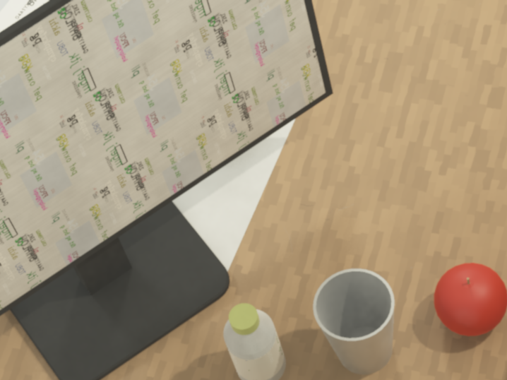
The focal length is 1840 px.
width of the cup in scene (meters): 0.08
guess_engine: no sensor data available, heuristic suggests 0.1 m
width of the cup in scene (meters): 0.08
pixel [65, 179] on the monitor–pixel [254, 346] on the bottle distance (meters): 0.26
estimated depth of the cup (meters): 1.95
